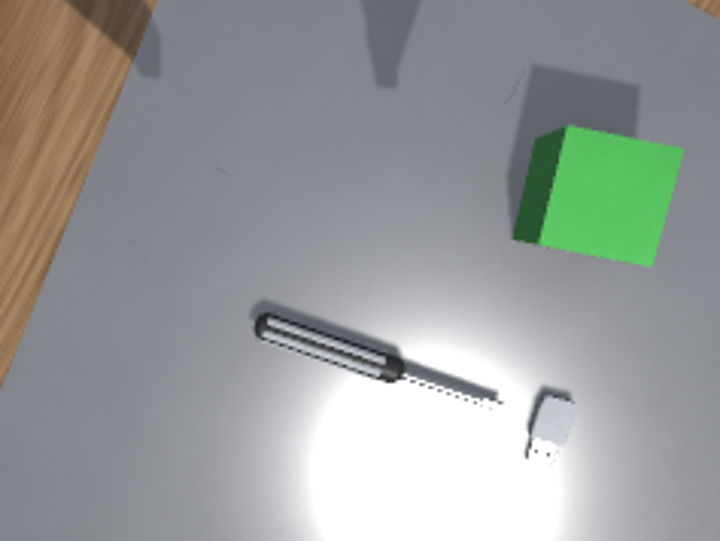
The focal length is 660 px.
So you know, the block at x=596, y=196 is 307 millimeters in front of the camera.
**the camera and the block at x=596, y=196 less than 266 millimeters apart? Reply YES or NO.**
NO.

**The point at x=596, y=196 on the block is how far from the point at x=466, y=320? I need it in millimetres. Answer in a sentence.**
I get 98 millimeters.

